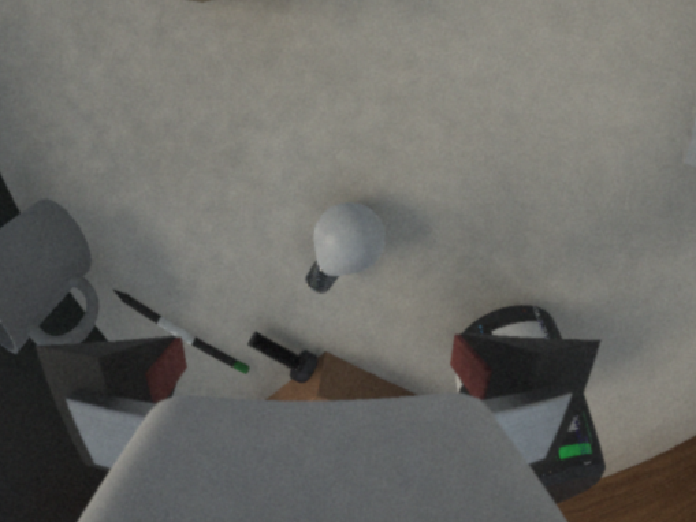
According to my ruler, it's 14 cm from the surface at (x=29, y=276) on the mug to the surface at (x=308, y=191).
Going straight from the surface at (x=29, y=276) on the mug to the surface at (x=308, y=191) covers 14 cm.
